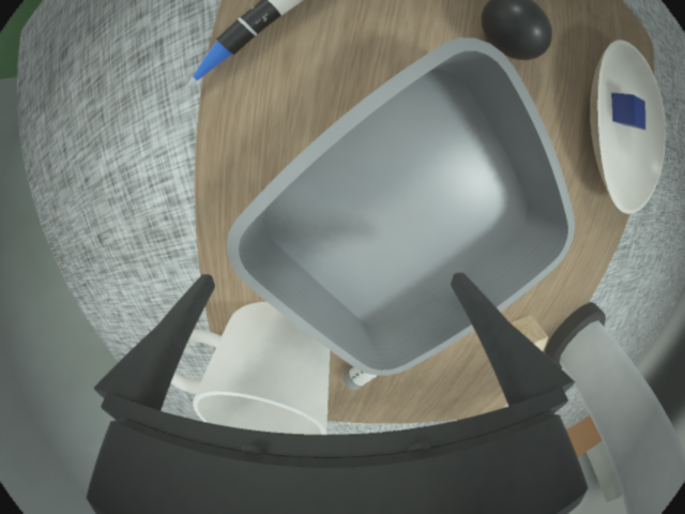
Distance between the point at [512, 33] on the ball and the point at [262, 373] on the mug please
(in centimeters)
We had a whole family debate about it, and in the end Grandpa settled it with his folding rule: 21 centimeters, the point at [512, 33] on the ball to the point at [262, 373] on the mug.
21

